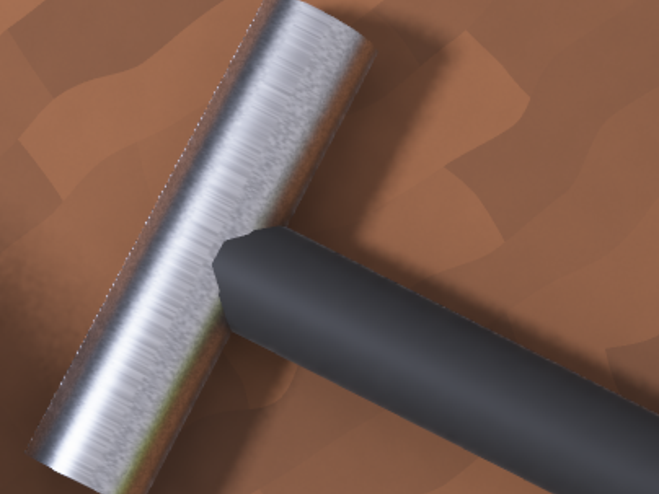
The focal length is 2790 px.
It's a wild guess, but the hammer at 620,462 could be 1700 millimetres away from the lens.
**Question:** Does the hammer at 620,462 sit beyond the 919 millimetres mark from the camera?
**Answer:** No.

